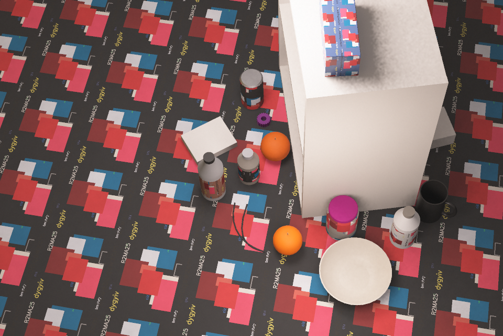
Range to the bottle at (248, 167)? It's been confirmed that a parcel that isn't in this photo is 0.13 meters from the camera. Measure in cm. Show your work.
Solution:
True size ≈ 5.7 cm
Edges: (238, 166), (259, 166)
Apparent size = 259 - 238 = 21 px
Focal length ≈ 910 px
Distance from the camera = focal length × true size / apparent size = 910 × 5.7 / 21 = 247.0 cm
